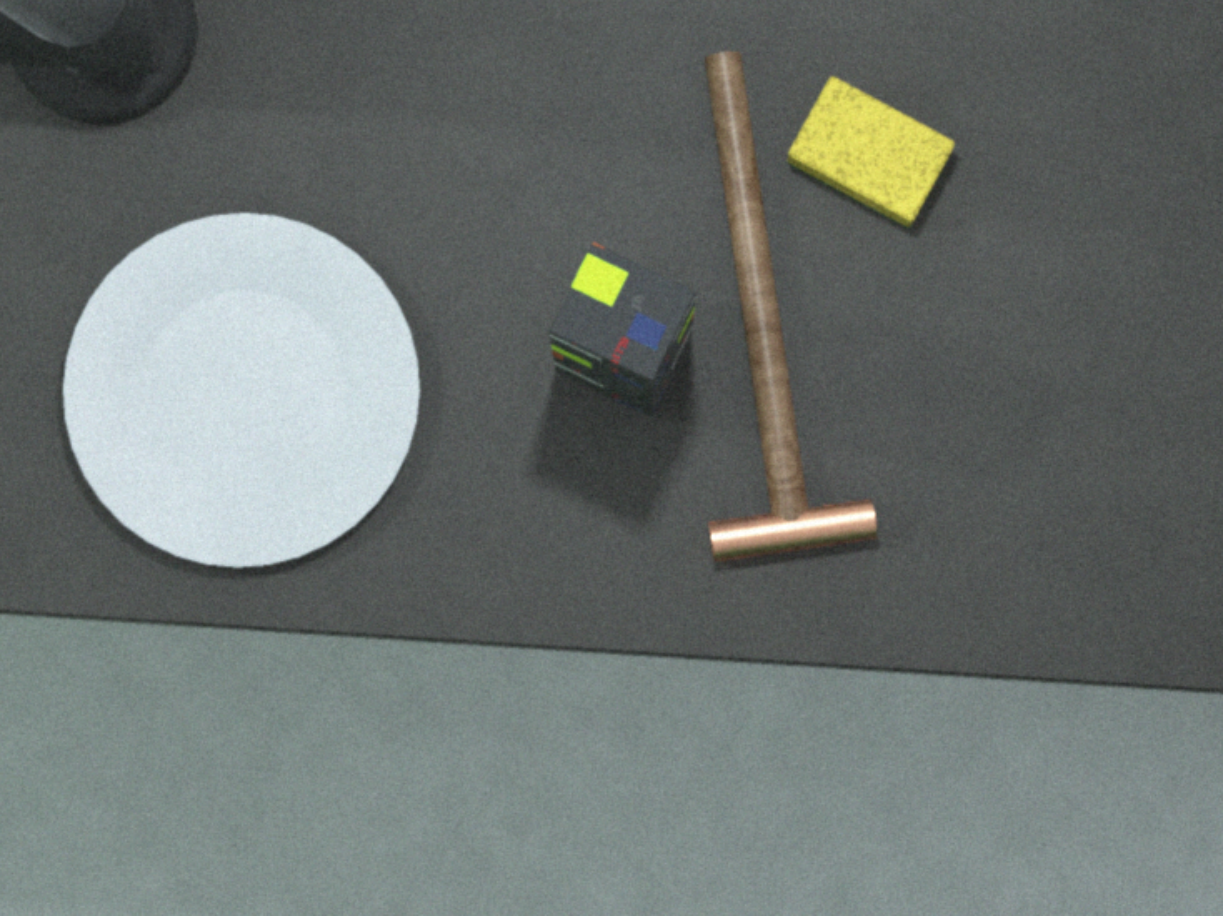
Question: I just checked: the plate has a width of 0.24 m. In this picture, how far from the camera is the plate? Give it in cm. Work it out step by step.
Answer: Physical size ≈ 24.0 cm, as given
Edges: (115, 515), (365, 265)
Apparent size = sqrt((365 - 115)^2 + (515 - 265)^2) = 354 px
Focal length ≈ 4180 px
Distance from the camera = focal length * physical size / apparent size = 4180 * 24.0 / 354 = 283.4 cm
